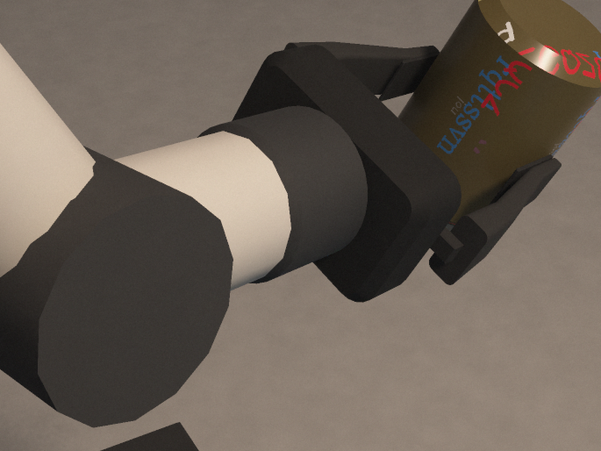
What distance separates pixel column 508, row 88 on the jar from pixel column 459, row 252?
7.7 cm.

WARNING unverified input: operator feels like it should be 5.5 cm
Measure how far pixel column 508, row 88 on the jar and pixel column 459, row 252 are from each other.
7.7 cm.

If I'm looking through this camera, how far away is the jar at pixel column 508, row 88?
42.8 cm.

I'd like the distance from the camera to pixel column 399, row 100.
229.5 cm.

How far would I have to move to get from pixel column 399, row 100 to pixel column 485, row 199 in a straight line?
185.5 cm.

